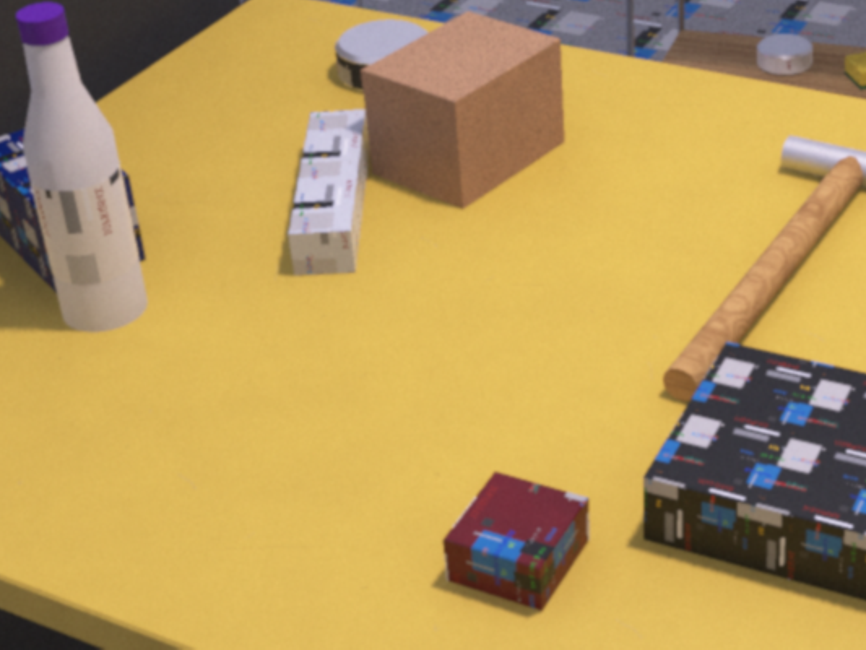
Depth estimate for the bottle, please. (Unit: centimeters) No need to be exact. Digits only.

112

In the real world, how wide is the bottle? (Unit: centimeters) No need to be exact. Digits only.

6

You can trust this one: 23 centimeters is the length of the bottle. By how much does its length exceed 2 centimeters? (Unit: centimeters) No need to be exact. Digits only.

21

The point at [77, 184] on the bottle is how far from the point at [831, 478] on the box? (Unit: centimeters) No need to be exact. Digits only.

52

